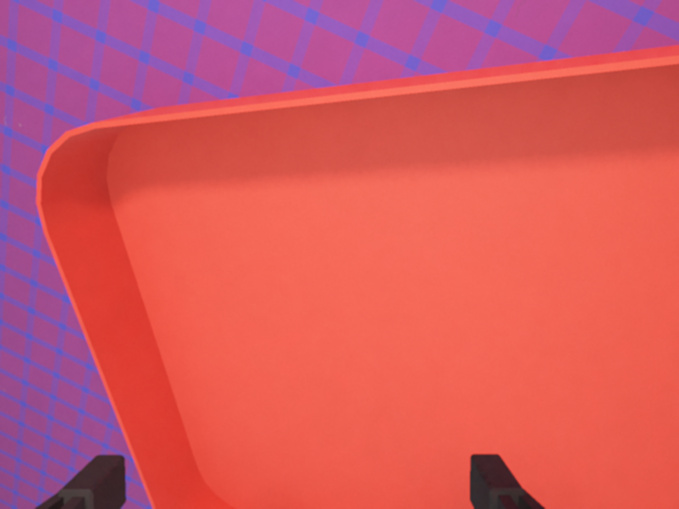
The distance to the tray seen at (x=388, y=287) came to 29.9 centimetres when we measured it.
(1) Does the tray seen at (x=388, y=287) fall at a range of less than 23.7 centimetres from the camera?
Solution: No
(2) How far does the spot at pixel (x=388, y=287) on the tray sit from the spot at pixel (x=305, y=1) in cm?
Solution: ~16.8 centimetres
